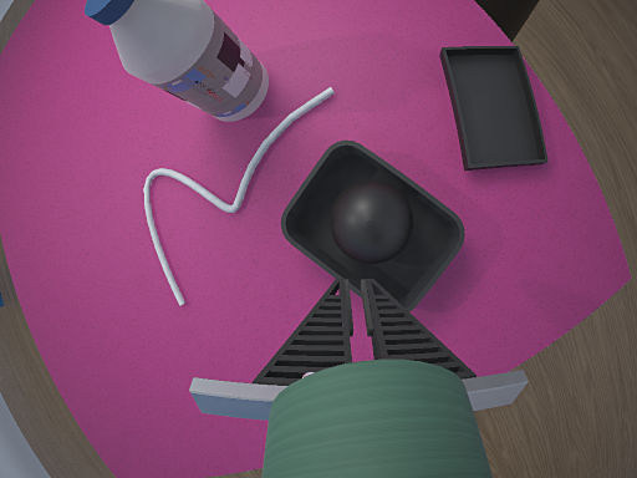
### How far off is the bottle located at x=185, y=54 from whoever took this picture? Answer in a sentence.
The camera is separated from the bottle located at x=185, y=54 by 149 mm.

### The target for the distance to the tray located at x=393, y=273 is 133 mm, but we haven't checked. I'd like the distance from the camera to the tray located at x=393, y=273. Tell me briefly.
The depth of the tray located at x=393, y=273 is 238 mm.

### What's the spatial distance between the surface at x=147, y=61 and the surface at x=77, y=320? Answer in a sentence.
The direct distance between the surface at x=147, y=61 and the surface at x=77, y=320 works out to 365 mm.

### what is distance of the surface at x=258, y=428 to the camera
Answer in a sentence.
The distance between the lens and the surface at x=258, y=428 is 278 mm.

